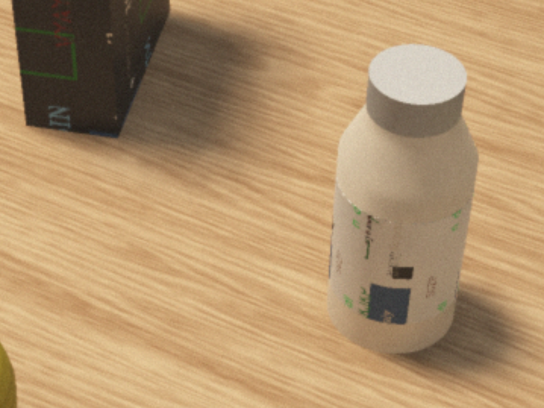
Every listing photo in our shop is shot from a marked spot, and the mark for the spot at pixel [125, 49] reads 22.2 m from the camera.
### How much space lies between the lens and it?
22.2 m can't be right. It looks like about 22.2 in.

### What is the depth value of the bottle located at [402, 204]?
roughly 17.7 in

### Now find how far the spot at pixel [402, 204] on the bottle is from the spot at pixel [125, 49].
roughly 6.4 in

